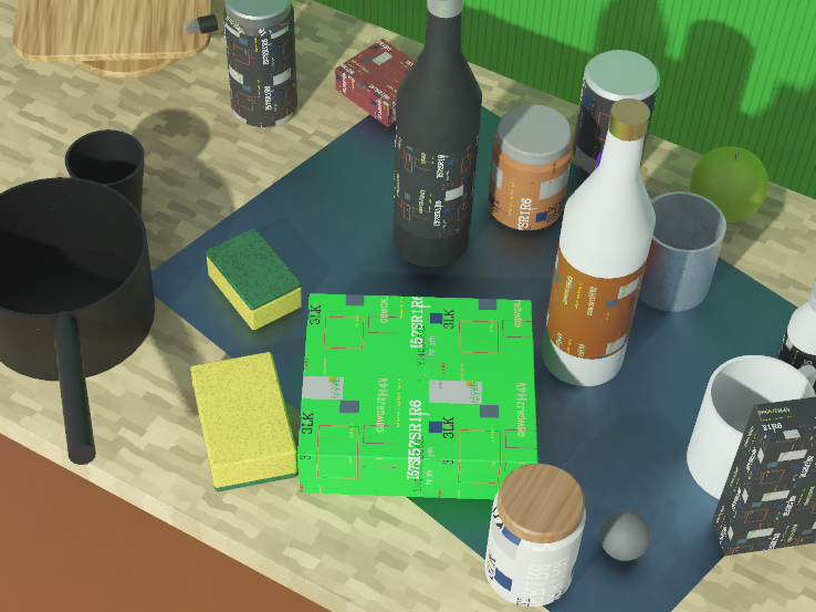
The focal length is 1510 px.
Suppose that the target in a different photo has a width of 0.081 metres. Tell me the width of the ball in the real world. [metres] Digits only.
0.04

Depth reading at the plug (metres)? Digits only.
1.51

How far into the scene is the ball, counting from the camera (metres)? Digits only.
1.25

